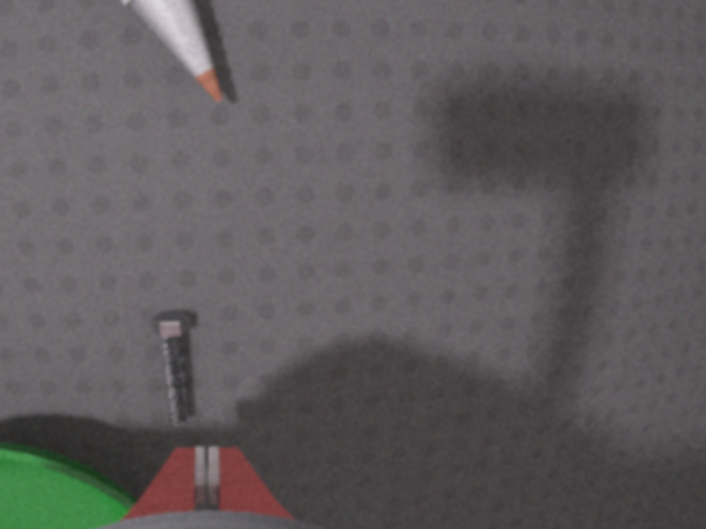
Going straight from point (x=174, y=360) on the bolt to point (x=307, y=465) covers 6.2 cm.
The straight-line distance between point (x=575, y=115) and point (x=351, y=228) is 8.1 cm.
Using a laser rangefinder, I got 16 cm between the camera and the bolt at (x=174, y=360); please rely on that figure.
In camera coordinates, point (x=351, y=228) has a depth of 16.8 cm.
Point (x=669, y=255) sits 20.3 cm from the camera.
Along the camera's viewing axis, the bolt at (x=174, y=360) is 16 cm out.
